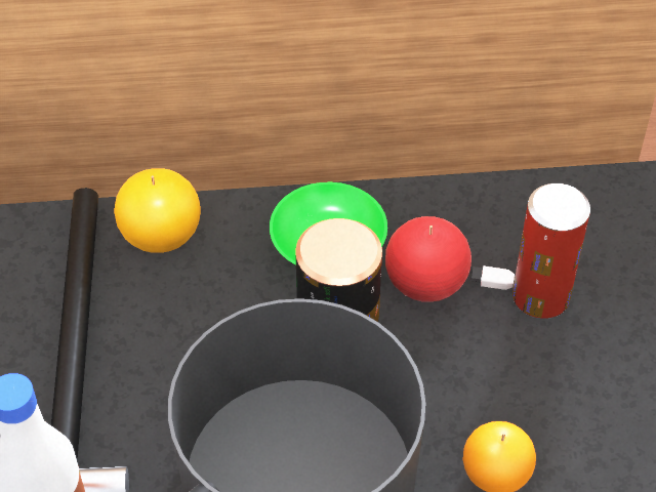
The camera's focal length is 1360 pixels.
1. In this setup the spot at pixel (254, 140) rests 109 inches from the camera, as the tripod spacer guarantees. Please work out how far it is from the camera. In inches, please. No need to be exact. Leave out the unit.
109
